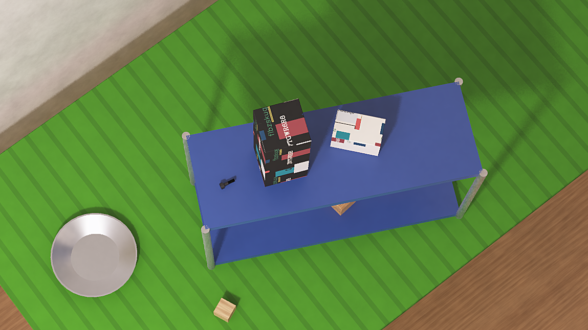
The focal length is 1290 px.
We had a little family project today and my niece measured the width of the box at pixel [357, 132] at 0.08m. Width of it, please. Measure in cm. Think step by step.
True size ~ 8.0 cm, as given
So the width is 8.0 cm.
